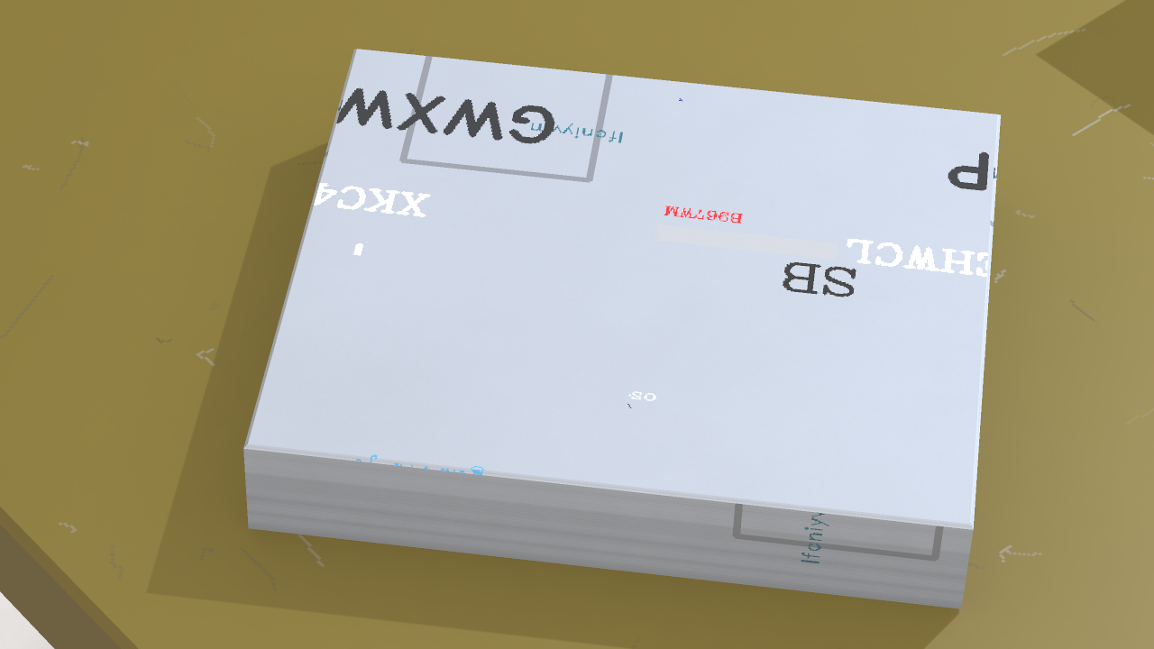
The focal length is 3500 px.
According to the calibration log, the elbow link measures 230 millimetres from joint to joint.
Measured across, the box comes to 155 millimetres.
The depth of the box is 774 millimetres.
